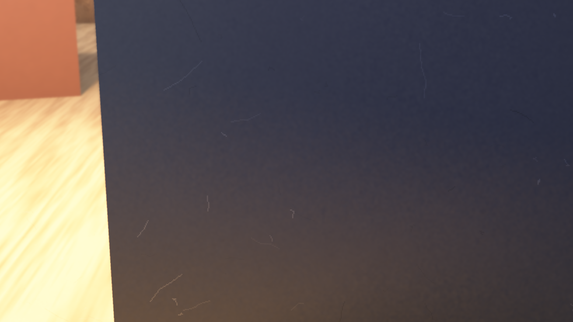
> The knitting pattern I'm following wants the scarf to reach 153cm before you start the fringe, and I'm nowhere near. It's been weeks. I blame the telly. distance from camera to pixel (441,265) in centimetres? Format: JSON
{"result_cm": 26.7}
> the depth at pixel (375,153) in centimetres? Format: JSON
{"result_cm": 26.2}
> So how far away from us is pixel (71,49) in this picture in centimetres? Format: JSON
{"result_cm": 86.5}
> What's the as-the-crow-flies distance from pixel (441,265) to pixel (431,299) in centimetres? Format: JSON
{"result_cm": 1.2}
